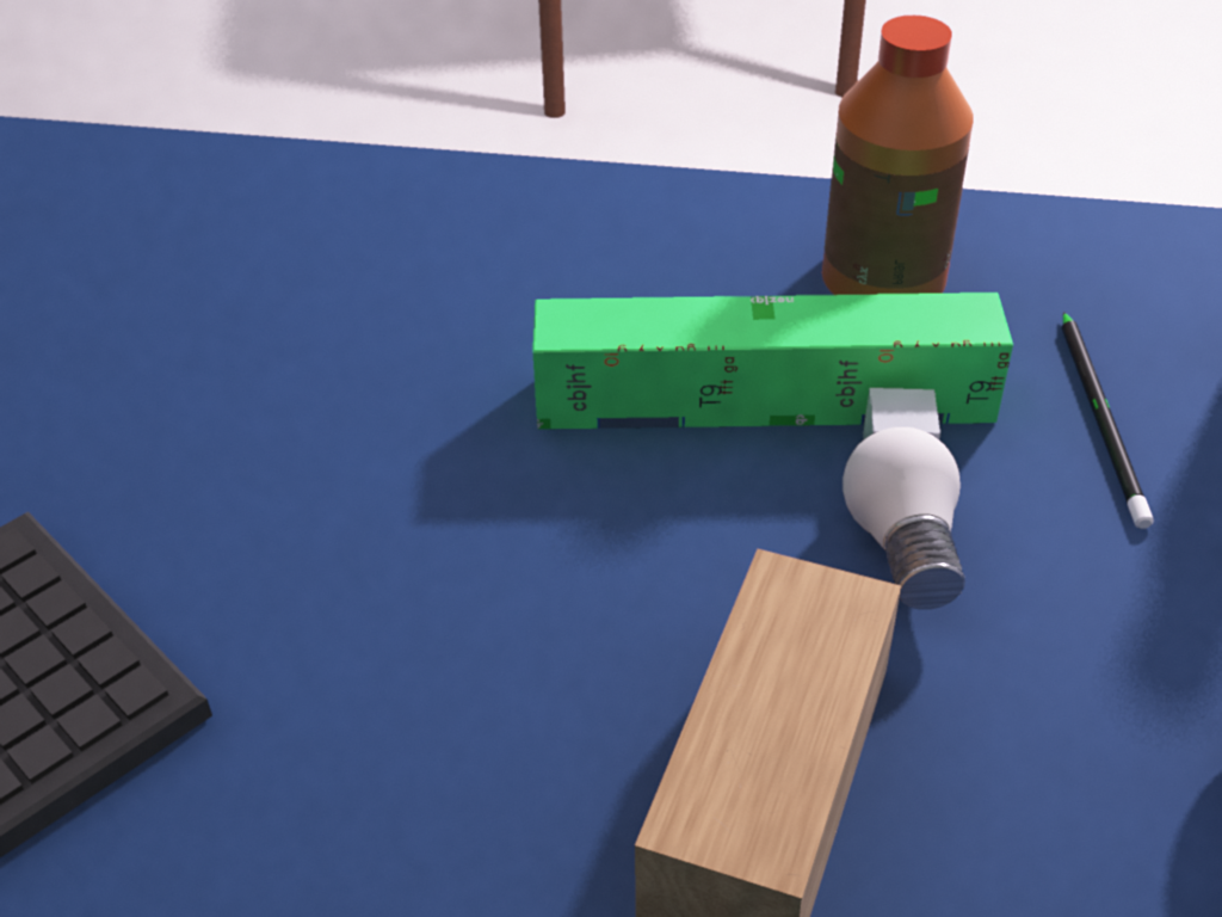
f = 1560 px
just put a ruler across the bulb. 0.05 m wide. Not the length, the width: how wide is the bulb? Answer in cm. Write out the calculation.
Real size = 5.0 cm (from the question)
So the width is 5.0 cm.
